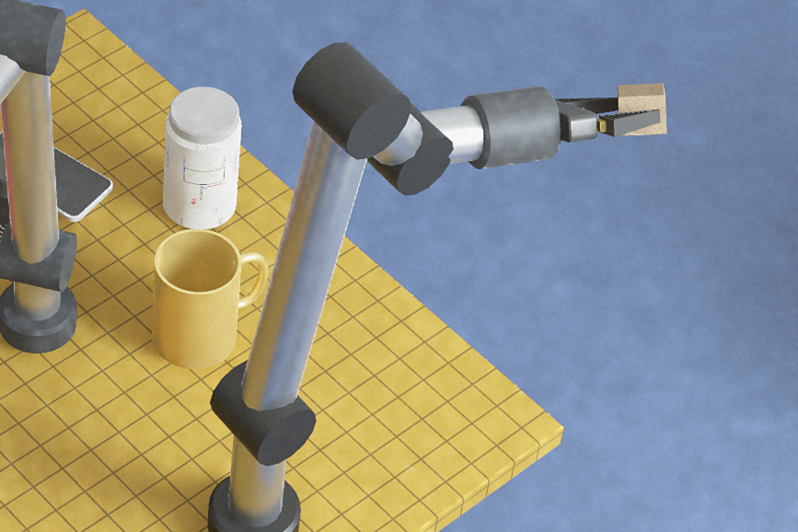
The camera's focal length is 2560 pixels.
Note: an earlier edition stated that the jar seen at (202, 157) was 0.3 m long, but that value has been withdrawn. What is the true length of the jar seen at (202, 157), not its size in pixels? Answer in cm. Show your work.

Distance from the camera ≈ 262.5 cm
Edges: (199, 229), (204, 87)
Size in the image = sqrt((204 - 199)^2 + (229 - 87)^2) = 142 px
True size = distance from the camera * size in the image / focal length = 262.5 * 142 / 2560 = 14.6 cm
